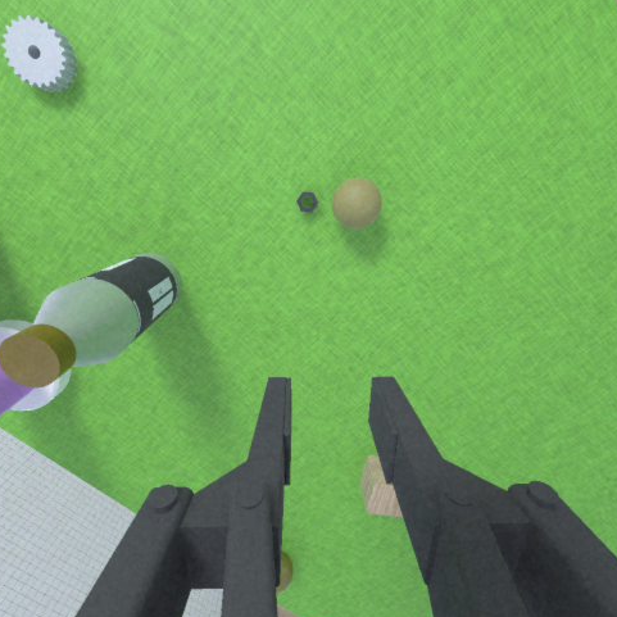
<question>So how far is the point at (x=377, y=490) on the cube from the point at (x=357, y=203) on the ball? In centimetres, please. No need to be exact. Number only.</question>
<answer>28</answer>
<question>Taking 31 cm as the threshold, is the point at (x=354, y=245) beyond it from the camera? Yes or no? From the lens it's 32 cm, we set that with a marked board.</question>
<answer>yes</answer>
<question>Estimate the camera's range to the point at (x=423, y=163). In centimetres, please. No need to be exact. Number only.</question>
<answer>30</answer>
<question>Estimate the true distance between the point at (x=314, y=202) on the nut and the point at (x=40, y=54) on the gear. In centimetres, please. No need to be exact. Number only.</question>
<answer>25</answer>
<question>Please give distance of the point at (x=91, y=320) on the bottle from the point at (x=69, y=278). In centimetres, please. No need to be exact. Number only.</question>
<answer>16</answer>
